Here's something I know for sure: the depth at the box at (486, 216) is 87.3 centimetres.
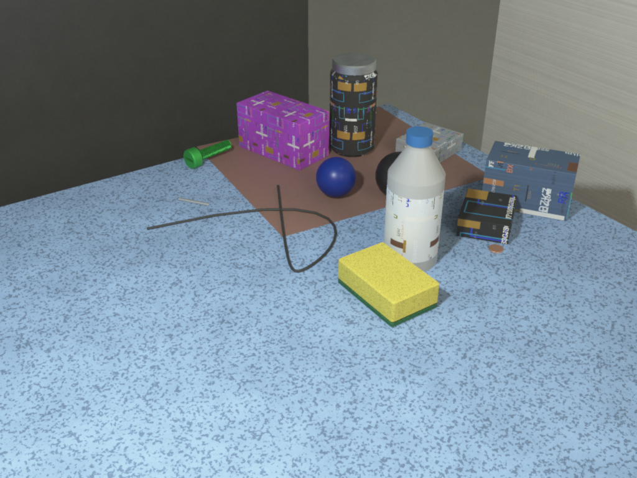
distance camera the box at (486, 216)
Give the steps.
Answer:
Distance from the camera ≈ 87.3 cm (your figure)
Answer: 87.3 cm
